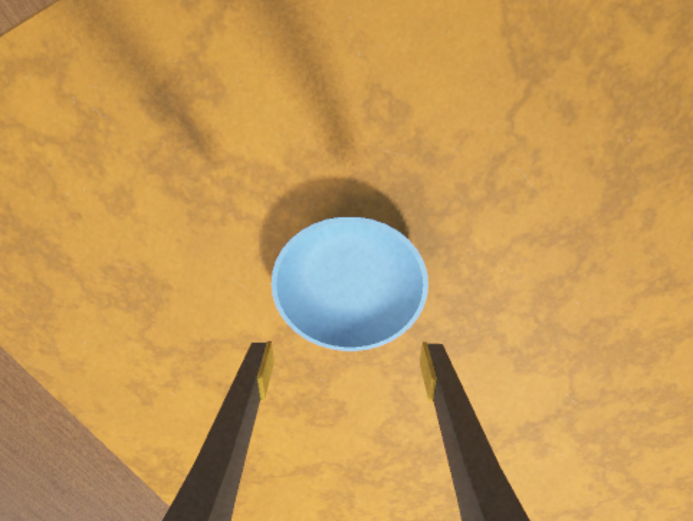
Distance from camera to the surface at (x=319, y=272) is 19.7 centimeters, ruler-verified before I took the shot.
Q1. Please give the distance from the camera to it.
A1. 19.7 centimeters

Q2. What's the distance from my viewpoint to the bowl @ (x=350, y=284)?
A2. 20 centimeters

